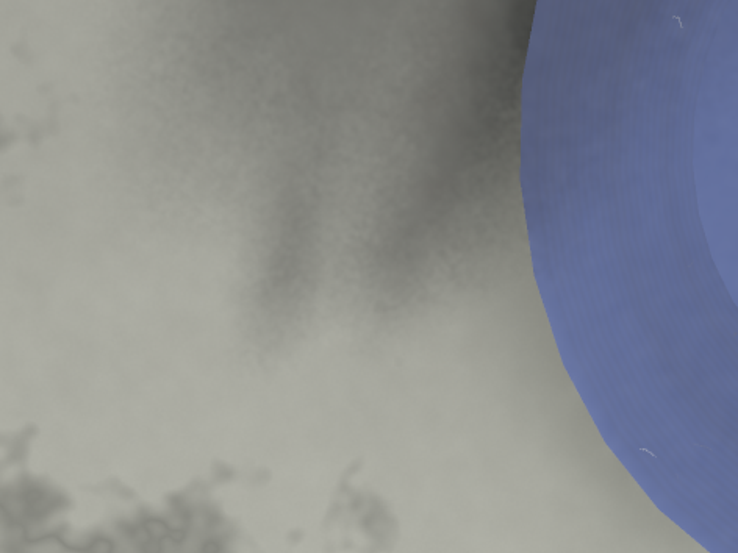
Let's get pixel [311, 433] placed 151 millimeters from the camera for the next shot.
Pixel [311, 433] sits 195 millimeters from the camera.
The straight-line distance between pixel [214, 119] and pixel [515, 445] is 107 millimeters.
